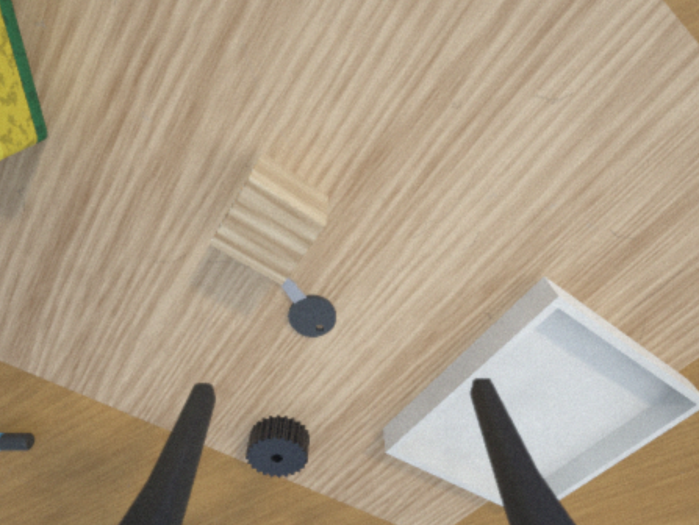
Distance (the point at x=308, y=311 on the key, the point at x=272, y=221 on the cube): 61 millimetres
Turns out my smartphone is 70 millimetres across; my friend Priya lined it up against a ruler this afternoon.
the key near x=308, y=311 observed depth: 205 millimetres
